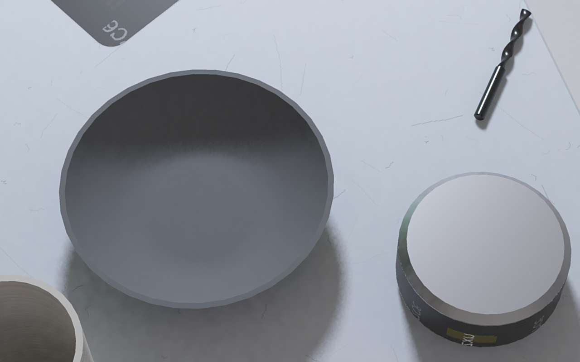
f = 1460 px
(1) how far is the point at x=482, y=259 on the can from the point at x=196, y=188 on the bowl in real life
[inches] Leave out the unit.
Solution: 6.2
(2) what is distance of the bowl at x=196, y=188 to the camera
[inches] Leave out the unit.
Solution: 30.2
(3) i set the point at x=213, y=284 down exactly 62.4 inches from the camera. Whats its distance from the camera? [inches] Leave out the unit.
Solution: 62.4
